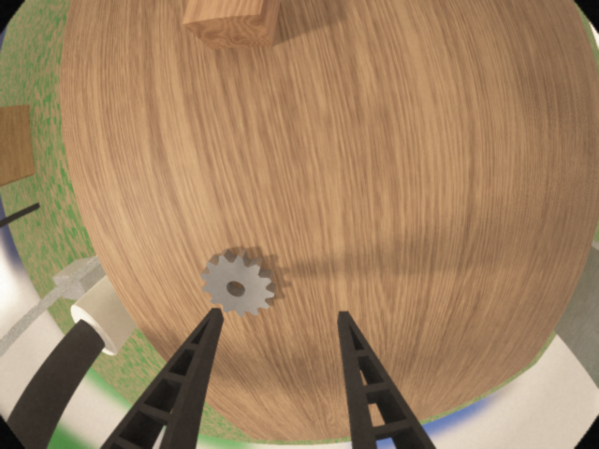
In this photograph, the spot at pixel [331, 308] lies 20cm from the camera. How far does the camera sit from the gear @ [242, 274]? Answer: 17.3cm.
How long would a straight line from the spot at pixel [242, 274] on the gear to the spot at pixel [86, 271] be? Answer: 184.7cm.
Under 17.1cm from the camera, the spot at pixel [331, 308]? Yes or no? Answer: No.
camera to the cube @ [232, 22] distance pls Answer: 8.4cm.
